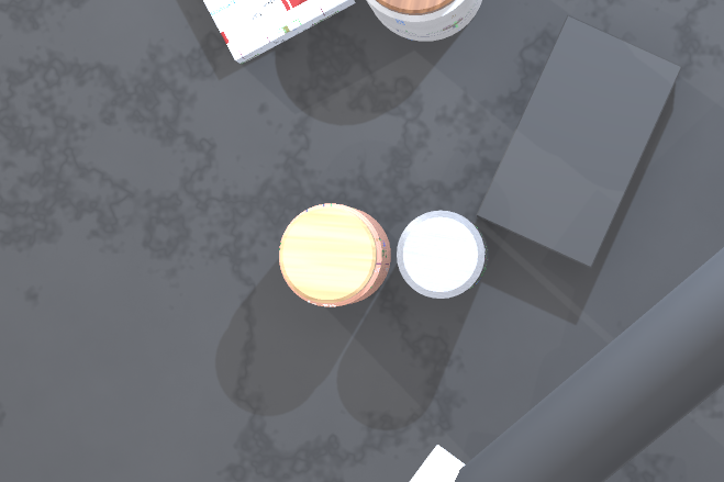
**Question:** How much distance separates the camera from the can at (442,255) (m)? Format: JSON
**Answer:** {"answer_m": 1.43}

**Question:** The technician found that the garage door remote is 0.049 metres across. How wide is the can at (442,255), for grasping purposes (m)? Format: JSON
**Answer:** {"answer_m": 0.05}

